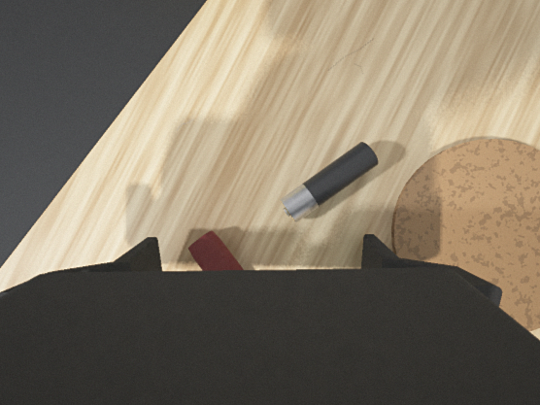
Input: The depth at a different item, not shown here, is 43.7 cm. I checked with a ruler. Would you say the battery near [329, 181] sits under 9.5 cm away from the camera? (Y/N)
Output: N
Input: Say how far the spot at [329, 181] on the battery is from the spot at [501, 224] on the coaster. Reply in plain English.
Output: Straight line: 8.9 cm.
